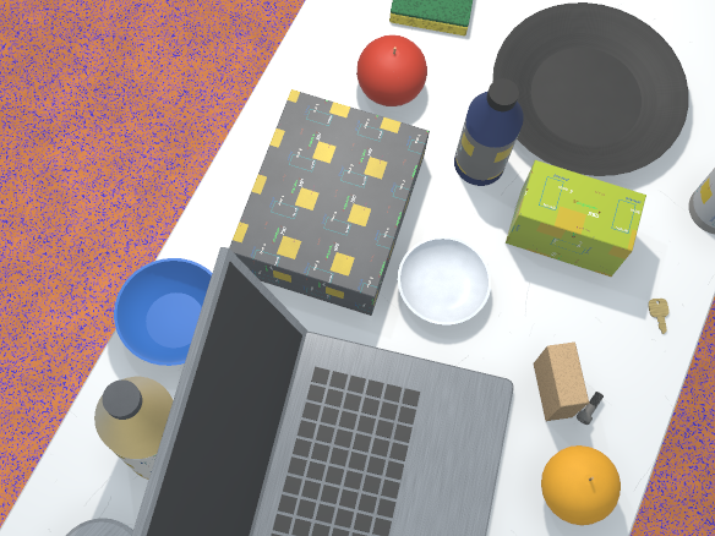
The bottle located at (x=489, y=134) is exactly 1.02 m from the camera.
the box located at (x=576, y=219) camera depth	1.03 m
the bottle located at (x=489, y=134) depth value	1.02 m
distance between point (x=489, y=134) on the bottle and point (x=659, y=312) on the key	0.27 m
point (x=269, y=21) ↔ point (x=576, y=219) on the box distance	1.13 m
